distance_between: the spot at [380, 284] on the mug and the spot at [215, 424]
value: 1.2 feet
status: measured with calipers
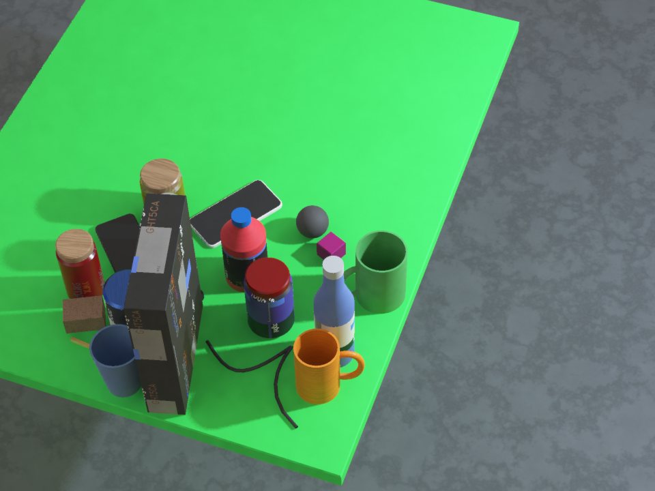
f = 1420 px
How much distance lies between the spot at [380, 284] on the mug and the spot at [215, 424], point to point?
It's 1.2 feet.
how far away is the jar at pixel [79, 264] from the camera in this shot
That's 7.9 feet.
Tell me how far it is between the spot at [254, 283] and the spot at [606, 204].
I get 4.9 feet.
